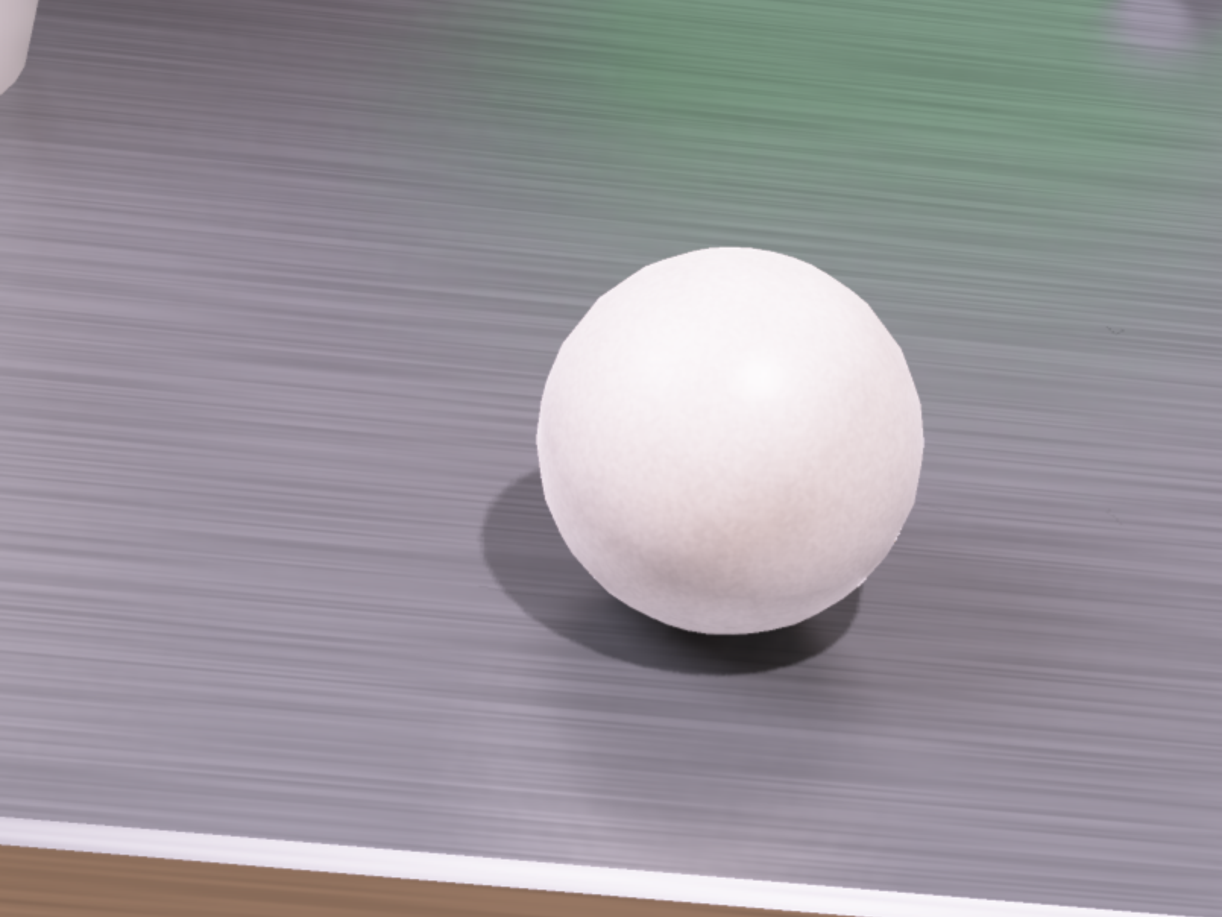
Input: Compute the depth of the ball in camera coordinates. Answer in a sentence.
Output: The ball is at a depth of 51 centimetres.
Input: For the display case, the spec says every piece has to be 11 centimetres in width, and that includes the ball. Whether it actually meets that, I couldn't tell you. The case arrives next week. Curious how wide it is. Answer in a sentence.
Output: The physical width of the ball comes out to 4 centimetres.
